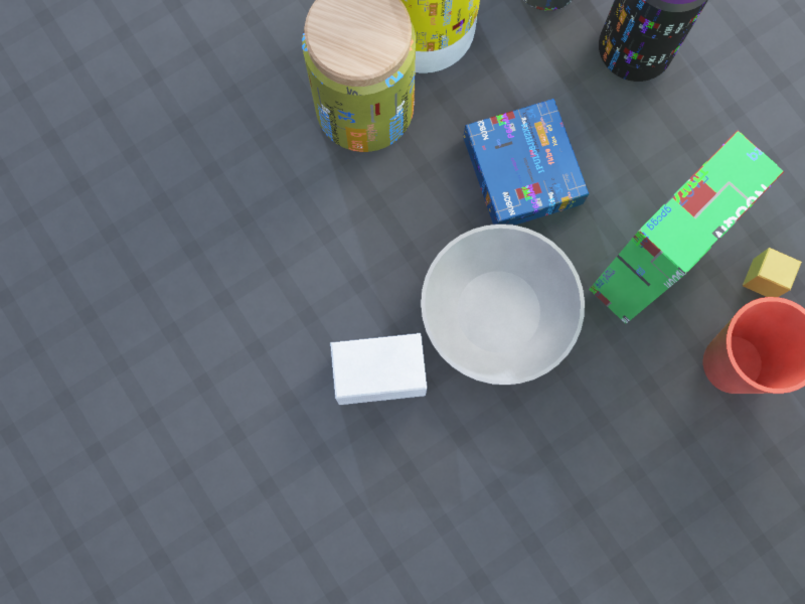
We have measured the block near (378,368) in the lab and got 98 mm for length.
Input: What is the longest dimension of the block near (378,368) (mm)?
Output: 98
